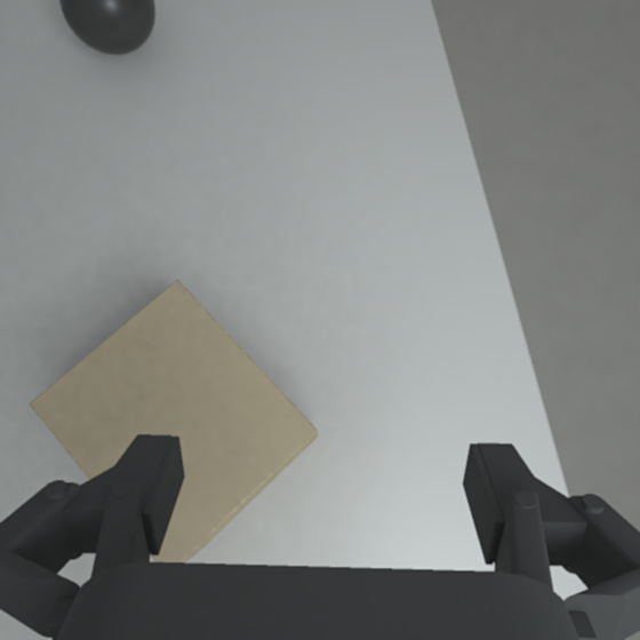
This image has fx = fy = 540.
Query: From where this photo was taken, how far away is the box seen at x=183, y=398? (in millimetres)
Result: Looks like 288 millimeters.
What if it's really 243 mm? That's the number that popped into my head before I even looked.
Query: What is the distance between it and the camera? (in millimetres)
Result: Looks like 288 millimeters.
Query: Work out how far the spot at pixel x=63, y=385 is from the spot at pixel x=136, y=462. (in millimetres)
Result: 182 millimeters
